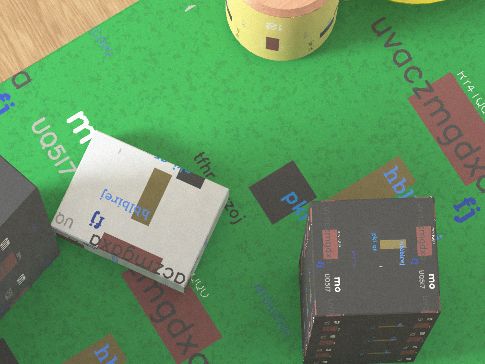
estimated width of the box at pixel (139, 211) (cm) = 10
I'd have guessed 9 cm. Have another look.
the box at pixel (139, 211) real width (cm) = 10
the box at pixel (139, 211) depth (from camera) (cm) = 153
